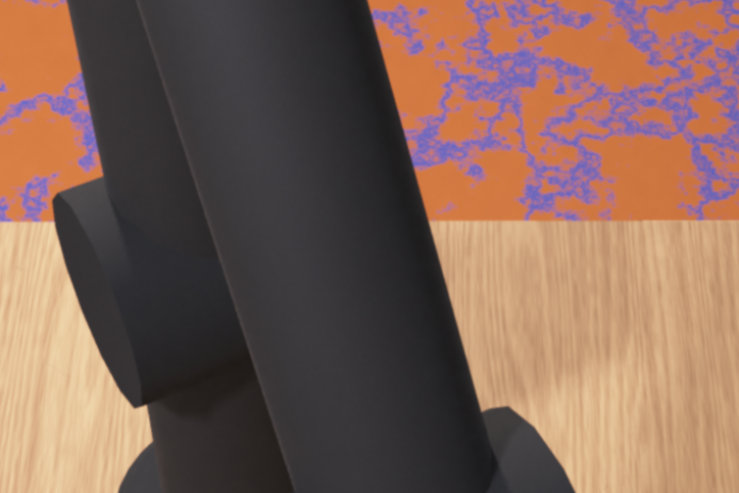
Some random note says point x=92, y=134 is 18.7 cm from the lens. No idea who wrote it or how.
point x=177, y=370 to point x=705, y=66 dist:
161.8 cm
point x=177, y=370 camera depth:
47.2 cm
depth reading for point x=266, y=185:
38.4 cm
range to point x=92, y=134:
197.9 cm
